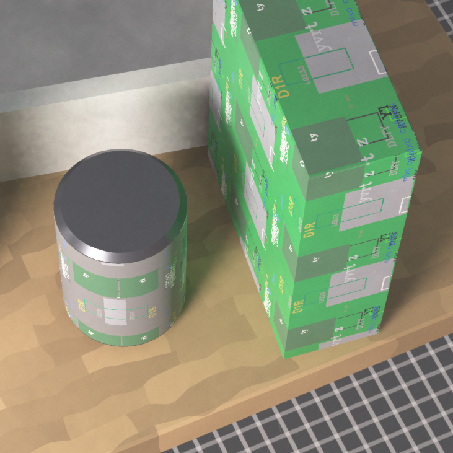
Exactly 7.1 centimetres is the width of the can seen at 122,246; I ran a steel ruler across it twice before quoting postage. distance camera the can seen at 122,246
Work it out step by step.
Actual span ~ 7.1 cm (from the question)
Edges: (57, 247), (186, 247)
Apparent span = 186 - 57 = 129 px
Focal length ~ 1690 px
Distance = focal length * actual span / apparent span = 1690 * 7.1 / 129 = 93.0 cm
